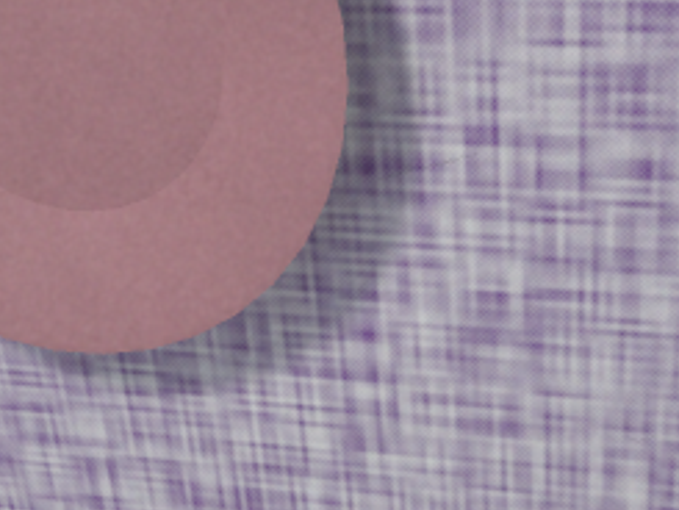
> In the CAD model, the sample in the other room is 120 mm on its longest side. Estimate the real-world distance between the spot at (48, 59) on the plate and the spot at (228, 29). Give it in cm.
5.9 cm
